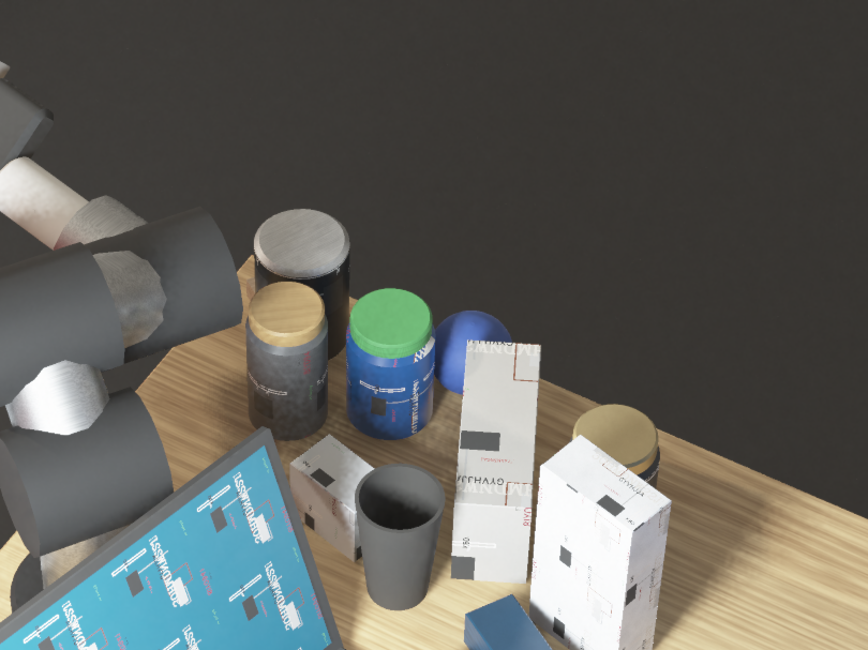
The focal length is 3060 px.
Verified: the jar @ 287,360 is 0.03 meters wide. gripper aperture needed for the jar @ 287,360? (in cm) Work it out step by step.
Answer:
Actual span ≈ 3.0 cm (given)
Answer: 3.0 cm
